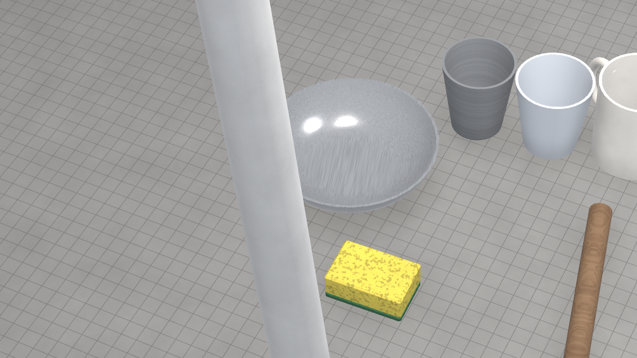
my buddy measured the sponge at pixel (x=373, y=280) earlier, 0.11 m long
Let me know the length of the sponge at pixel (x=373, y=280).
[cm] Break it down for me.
Real size ≈ 11.0 cm (your figure)
No estimate is needed, so the answer is 11.0 cm.
